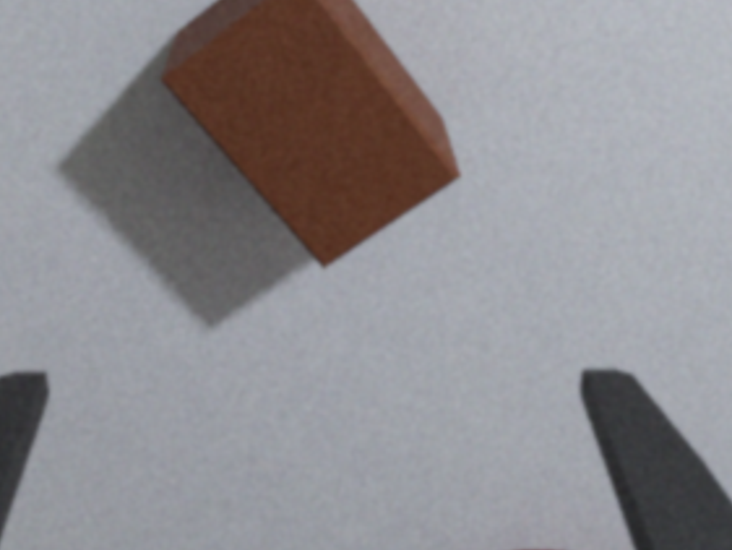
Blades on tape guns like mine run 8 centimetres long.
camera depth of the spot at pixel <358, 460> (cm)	38
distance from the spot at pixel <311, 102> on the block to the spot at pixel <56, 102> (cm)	9
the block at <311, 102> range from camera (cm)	27
